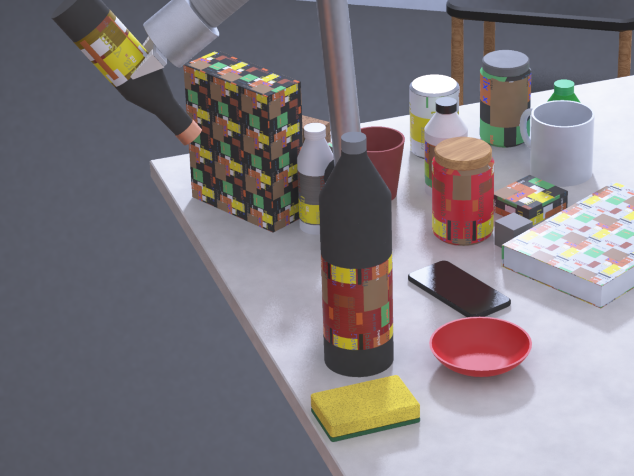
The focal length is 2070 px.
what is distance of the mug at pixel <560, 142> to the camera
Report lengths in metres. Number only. 2.98
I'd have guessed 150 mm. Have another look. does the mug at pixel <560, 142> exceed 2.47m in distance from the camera Yep
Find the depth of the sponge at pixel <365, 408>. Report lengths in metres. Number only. 2.47
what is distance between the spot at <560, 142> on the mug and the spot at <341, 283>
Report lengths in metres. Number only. 0.59
